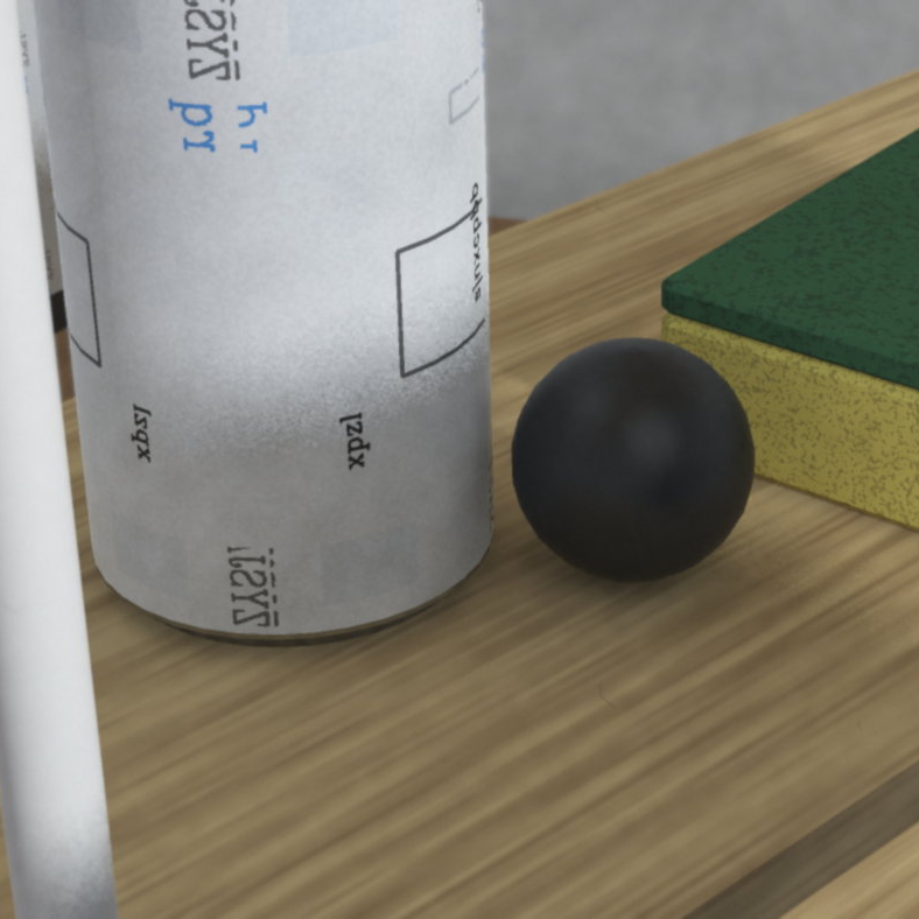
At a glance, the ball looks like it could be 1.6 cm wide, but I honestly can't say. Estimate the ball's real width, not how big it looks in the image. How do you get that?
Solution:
Distance from the camera ≈ 41.4 cm
Endpoints: (547, 546), (718, 374)
Span in pixels = √((718 - 547)² + (546 - 374)²) = 243 px
Focal length ≈ 2590 px
Real span = distance from the camera · span in pixels / focal length = 41.4 · 243 / 2590 = 3.9 cm
